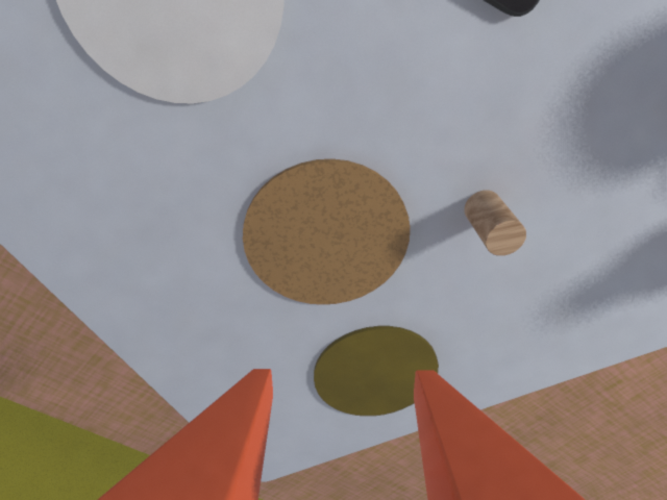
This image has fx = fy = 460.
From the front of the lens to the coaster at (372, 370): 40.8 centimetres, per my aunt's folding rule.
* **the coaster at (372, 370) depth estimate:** 40.8 centimetres
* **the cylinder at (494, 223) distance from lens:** 28.9 centimetres
